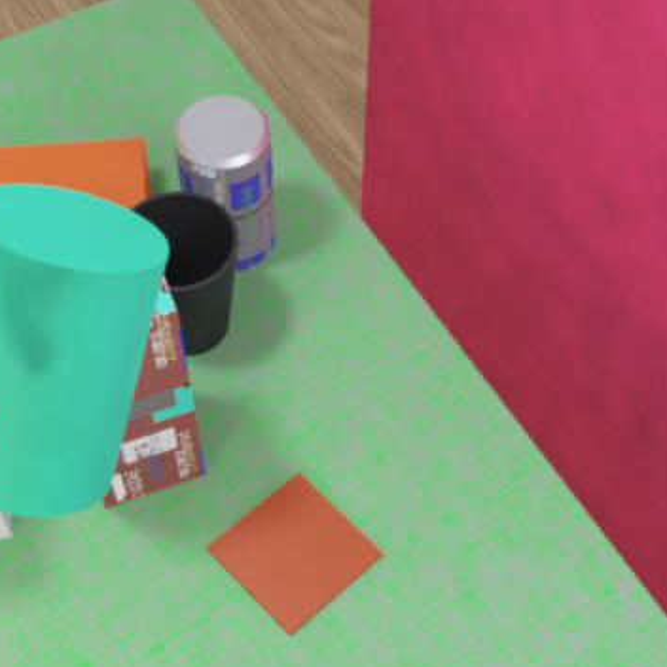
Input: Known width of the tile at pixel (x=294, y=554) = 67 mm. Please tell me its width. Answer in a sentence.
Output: Edge to edge, the tile at pixel (x=294, y=554) spans 67 mm.
